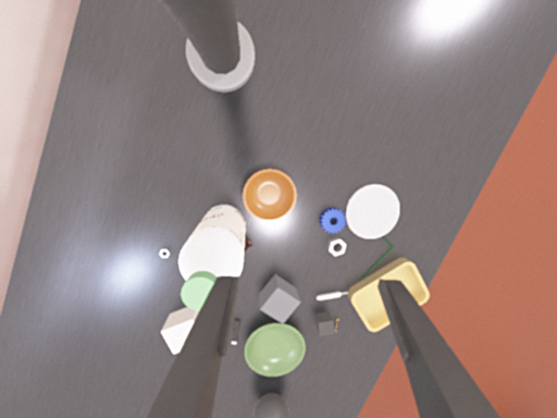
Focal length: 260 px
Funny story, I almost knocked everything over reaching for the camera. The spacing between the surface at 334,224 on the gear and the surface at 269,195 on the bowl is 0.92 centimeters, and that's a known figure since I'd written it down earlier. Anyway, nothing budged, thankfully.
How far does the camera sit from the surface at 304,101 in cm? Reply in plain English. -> The camera is 39.1 centimeters from the surface at 304,101.
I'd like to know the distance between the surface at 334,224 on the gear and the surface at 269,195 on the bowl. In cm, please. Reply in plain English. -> About 11.5 centimeters, going by the photo. Is 0.92 centimeters a typo?
